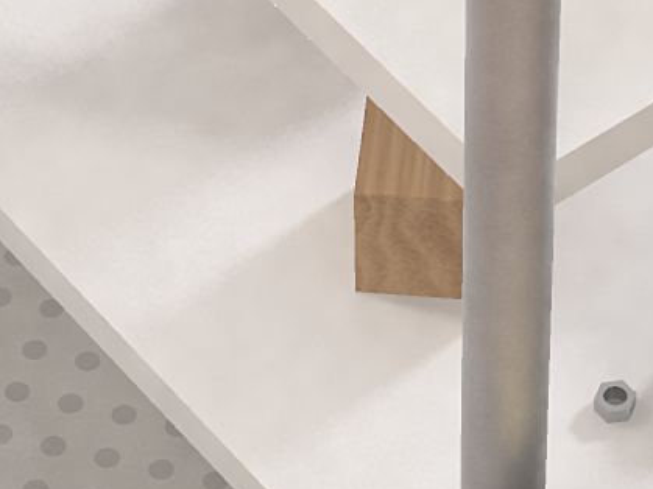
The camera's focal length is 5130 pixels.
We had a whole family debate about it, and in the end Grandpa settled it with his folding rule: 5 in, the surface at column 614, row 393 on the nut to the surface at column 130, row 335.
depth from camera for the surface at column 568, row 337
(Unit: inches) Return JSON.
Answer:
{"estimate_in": 52.4}
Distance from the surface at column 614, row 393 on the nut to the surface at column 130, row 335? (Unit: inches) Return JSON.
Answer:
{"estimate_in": 5}
